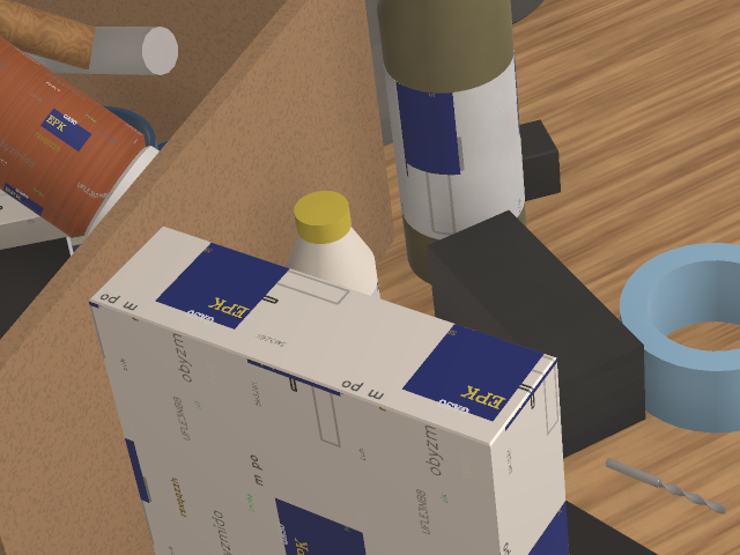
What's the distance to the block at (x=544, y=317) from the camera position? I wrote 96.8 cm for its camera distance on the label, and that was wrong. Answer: 113.7 cm
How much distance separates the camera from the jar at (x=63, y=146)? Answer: 104.8 cm
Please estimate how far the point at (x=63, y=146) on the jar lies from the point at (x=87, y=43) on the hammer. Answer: 11.8 cm
